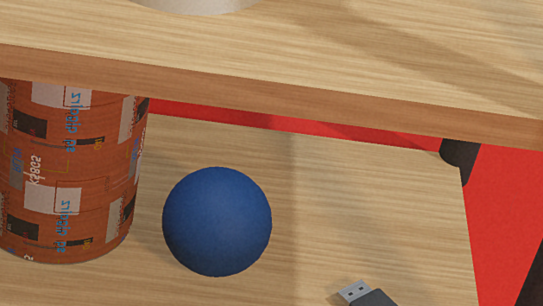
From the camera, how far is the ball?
Around 591 mm.
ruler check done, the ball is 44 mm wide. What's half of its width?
That comes to 22 mm.
